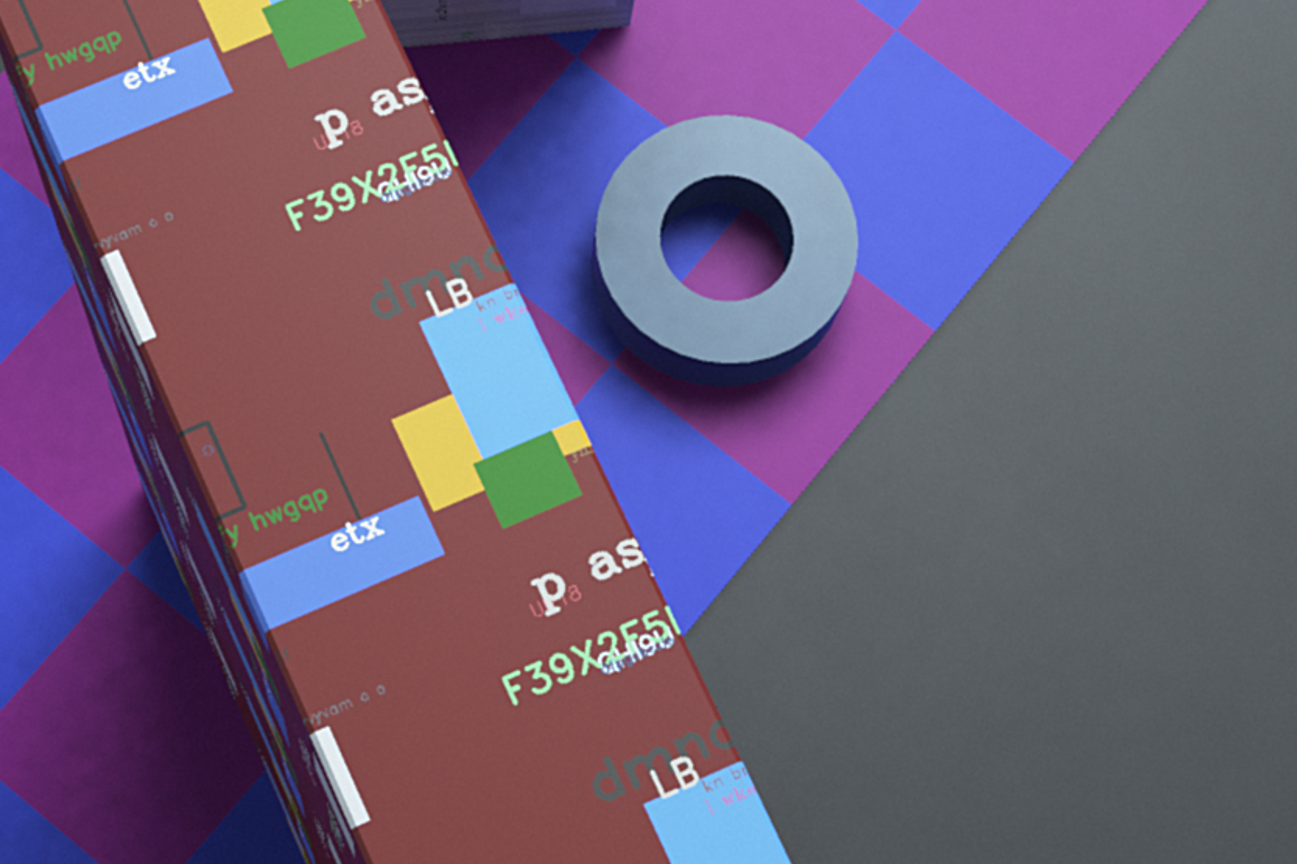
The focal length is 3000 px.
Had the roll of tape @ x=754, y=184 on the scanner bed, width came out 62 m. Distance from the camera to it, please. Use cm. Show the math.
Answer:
62 m can't be right, so I'll go by the picture.
Physical span ≈ 6.2 cm
Endpoints: (598, 217), (849, 285)
Span in the image = √((849 - 598)² + (285 - 217)²) = 260 px
Depth = focal length · physical span / span in the image = 3000 · 6.2 / 260 = 71.5 cm
